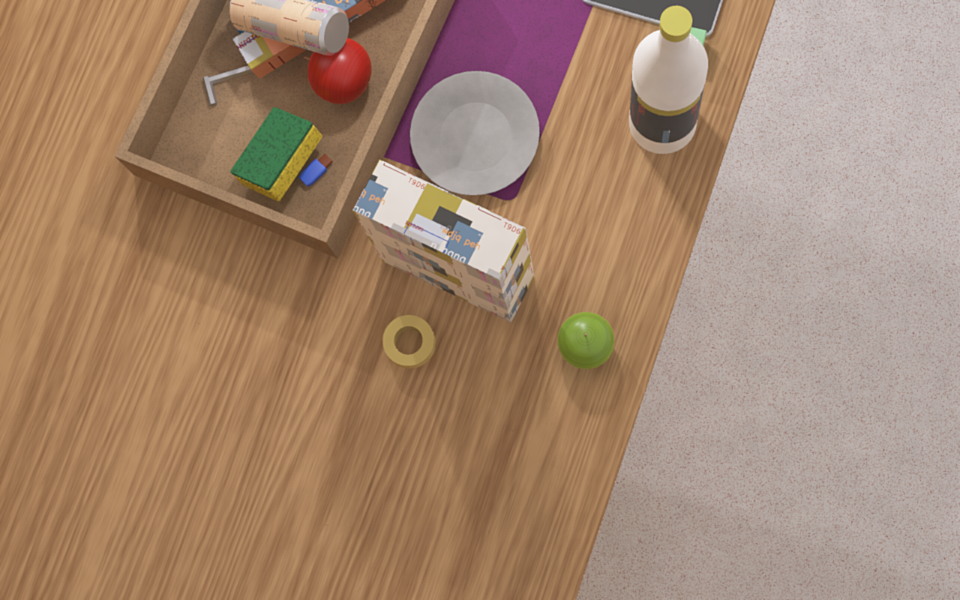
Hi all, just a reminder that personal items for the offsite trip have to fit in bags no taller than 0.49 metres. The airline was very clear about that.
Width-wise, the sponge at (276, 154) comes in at 0.07 metres.
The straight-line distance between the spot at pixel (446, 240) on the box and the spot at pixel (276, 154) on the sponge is 0.3 metres.
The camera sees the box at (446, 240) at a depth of 1.52 metres.
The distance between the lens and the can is 1.69 metres.
